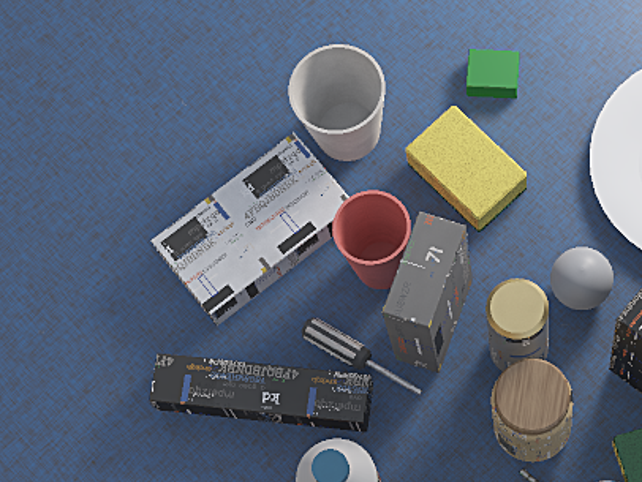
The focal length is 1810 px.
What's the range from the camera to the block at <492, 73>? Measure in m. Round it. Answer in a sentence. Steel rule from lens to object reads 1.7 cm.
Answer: Roughly 1.7m. The 1.7 cm figure must have the wrong number or unit.
